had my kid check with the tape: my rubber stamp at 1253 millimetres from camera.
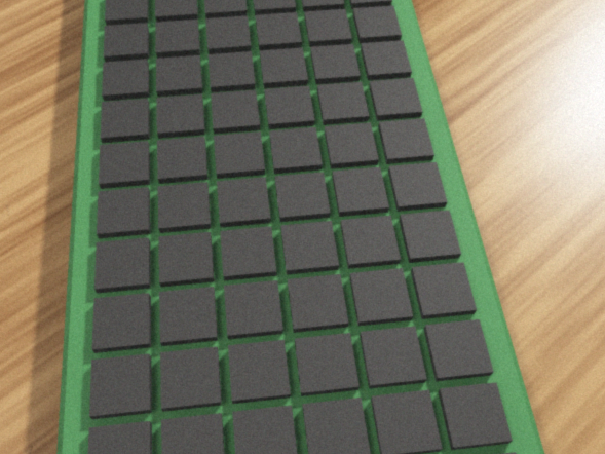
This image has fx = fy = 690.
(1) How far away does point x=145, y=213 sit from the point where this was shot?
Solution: ~217 millimetres
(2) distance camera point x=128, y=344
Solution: ~194 millimetres
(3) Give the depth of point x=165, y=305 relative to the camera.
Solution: ~201 millimetres
